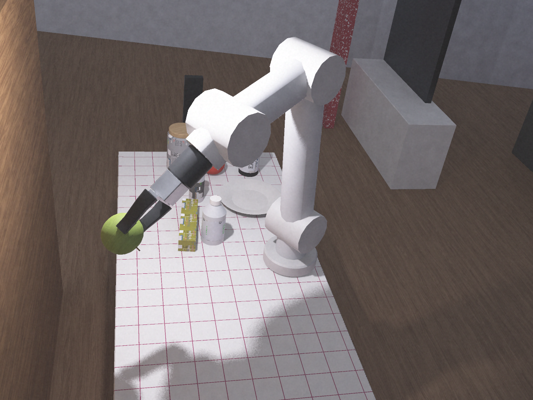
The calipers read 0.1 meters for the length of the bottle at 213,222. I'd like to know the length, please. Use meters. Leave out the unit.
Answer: 0.1
